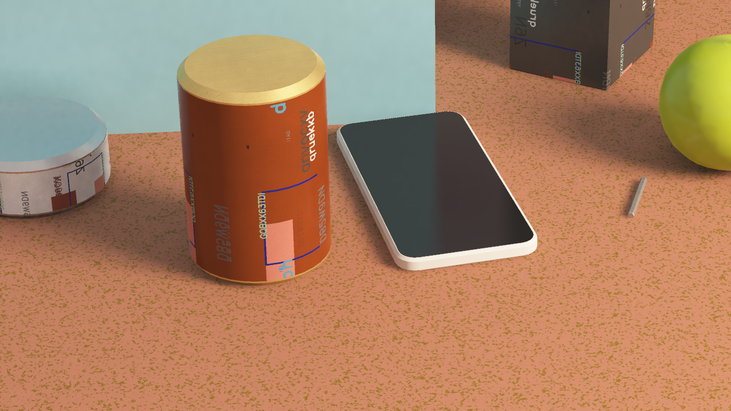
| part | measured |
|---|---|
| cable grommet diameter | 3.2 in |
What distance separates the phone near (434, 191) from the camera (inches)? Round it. 44 in.
